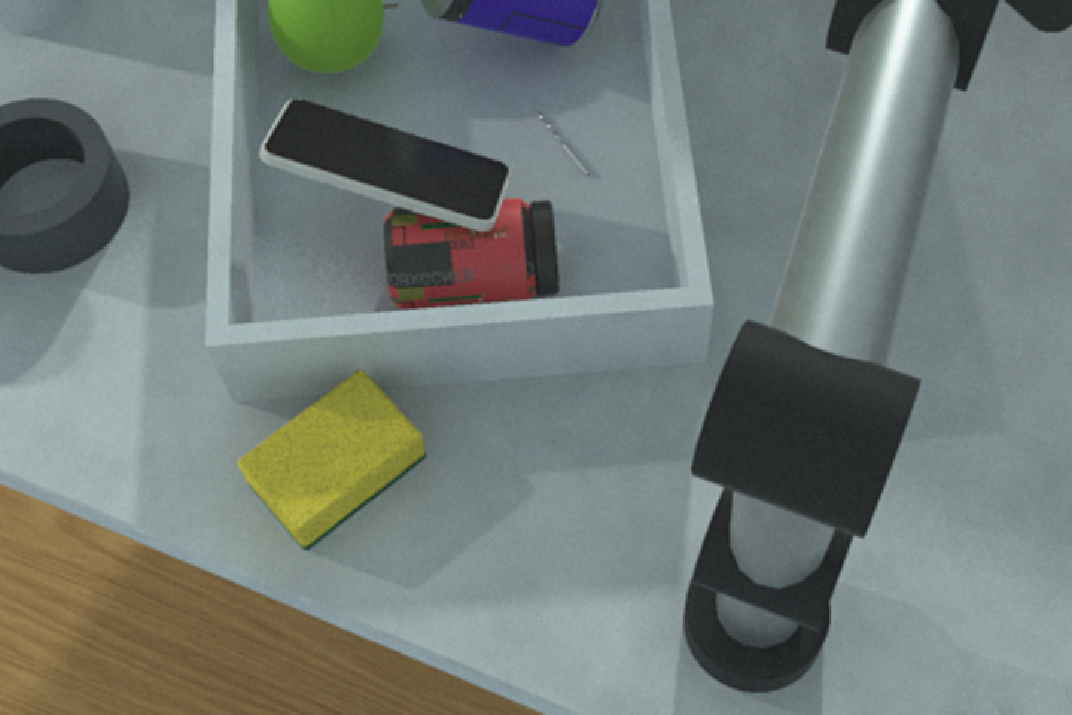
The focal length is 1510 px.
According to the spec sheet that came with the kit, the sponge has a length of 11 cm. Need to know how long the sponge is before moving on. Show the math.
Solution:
Actual span = 11.0 cm (as stated)
There's nothing to calculate: the length is 11.0 cm.
